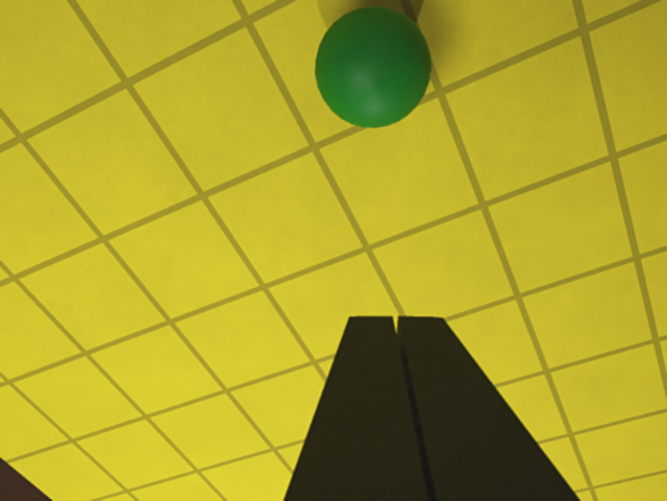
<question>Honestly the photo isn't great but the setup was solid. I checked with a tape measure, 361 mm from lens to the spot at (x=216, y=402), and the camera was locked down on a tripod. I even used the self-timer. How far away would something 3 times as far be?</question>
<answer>1083 mm</answer>
